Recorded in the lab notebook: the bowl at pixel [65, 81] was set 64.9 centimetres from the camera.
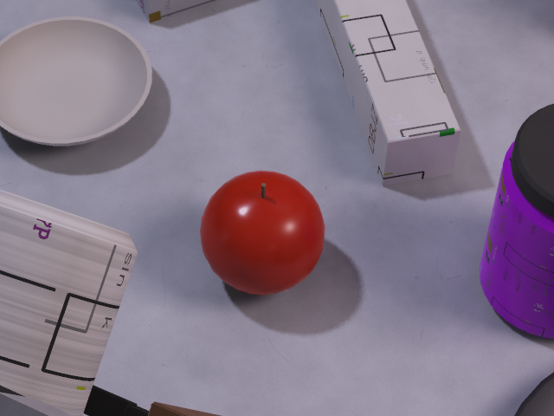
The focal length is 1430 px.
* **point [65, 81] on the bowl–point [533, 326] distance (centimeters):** 23.9
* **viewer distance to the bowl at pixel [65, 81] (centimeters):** 64.9
